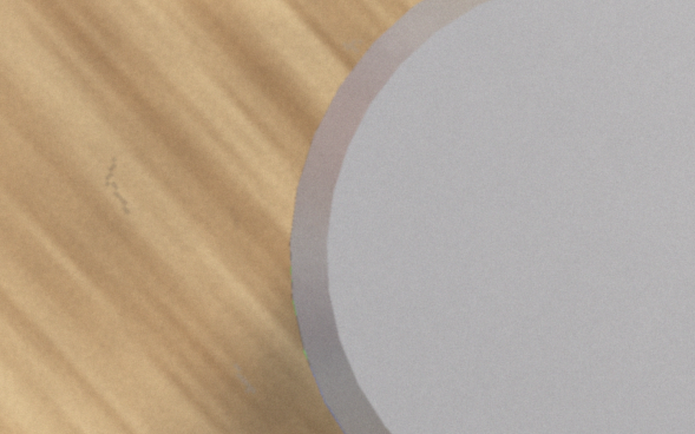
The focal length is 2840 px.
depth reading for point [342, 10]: 417 millimeters
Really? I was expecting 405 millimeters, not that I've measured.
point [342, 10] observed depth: 417 millimeters
